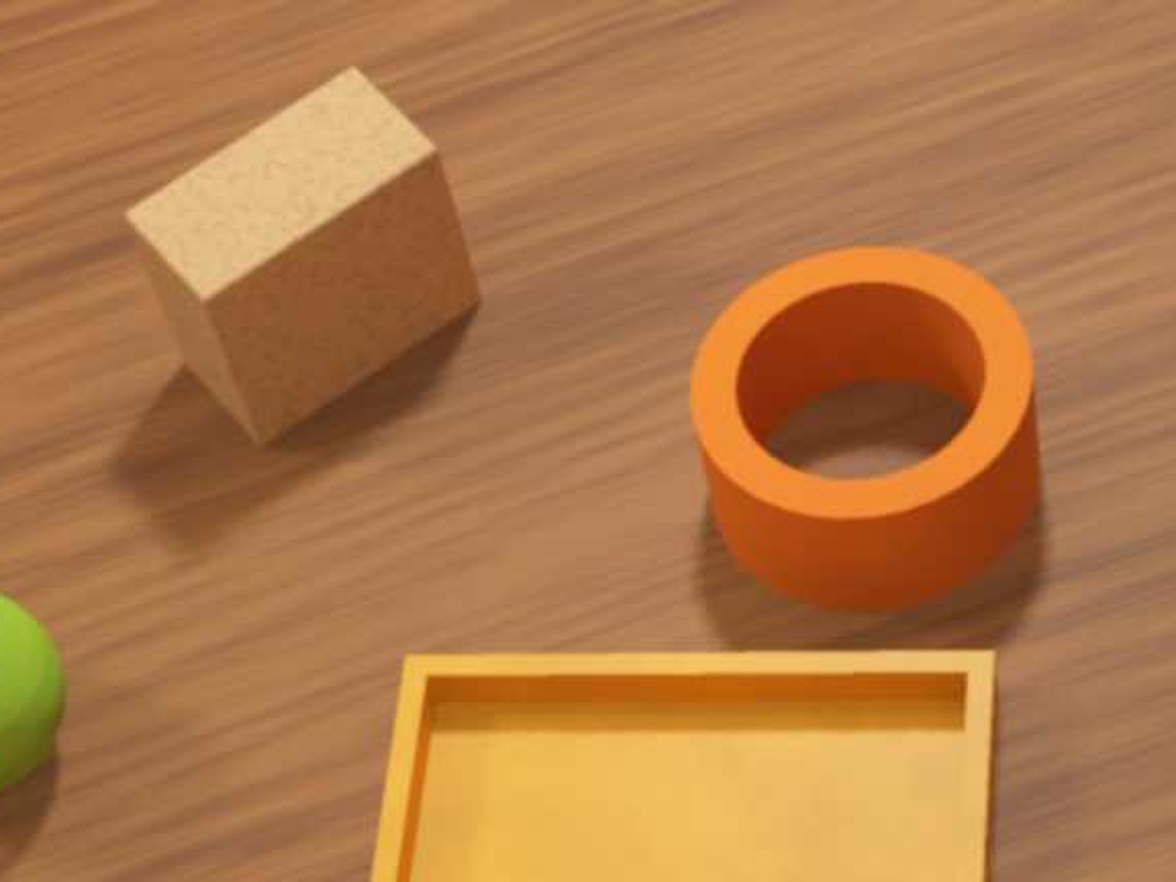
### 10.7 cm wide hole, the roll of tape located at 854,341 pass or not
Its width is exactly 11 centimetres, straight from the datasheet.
No

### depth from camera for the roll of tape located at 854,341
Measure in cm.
Roughly 118.1 cm

